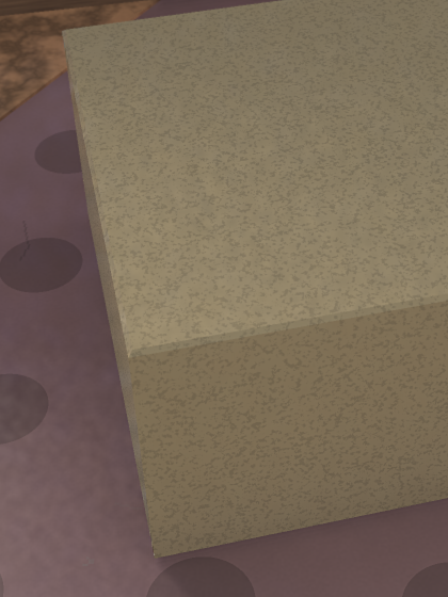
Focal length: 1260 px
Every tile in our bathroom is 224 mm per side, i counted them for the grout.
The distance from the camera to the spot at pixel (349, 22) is 267 mm.
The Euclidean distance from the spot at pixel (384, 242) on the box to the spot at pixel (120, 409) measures 74 mm.
